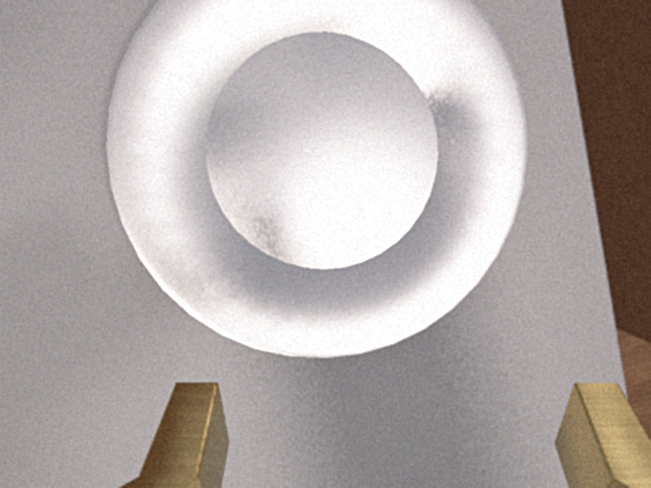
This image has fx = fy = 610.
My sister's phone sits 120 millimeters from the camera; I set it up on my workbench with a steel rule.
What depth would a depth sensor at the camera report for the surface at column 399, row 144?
The camera is 332 millimeters from the surface at column 399, row 144.
